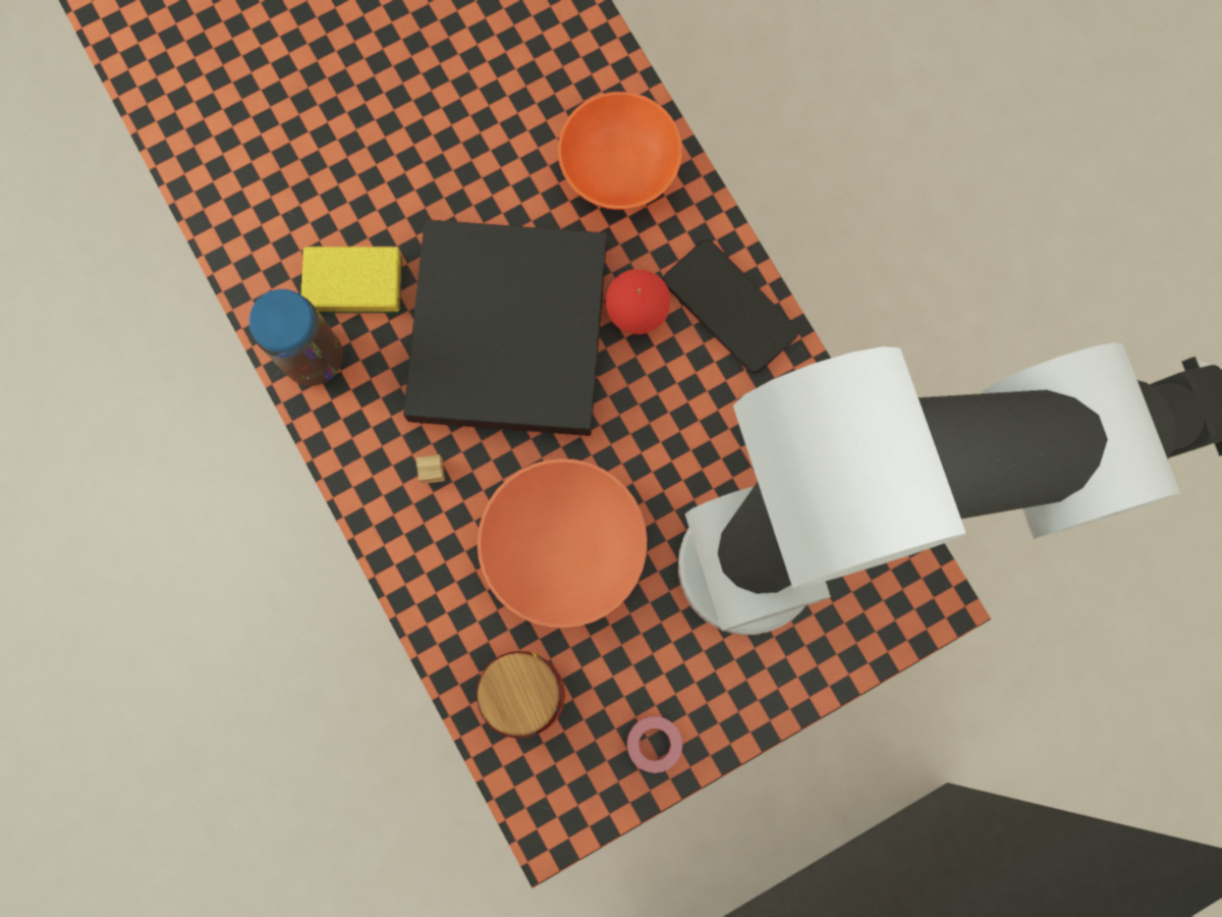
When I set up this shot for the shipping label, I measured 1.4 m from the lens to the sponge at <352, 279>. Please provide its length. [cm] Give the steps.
Depth = 140.0 cm (as stated)
Opposite edges: (302, 279), (400, 279)
Size in the image = 400 - 302 = 98 px
Focal length ≈ 1330 px
True size = depth · size in the image / focal length = 140.0 · 98 / 1330 = 10.3 cm
